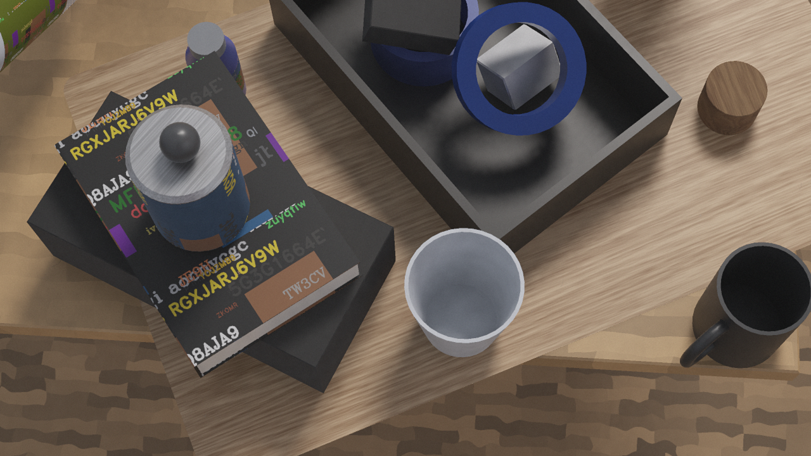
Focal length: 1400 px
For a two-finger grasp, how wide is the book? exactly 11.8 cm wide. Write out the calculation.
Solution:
True span = 11.8 cm (as stated)
There's nothing to calculate: the width is 11.8 cm.
